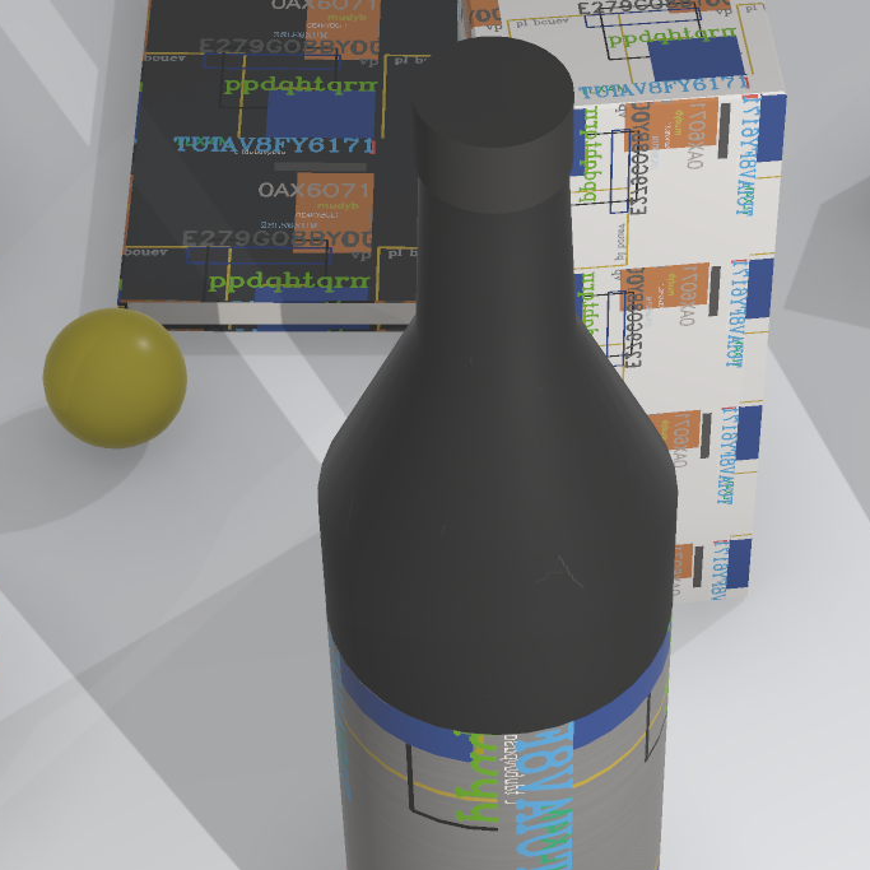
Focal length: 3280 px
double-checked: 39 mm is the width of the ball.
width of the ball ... 39 mm
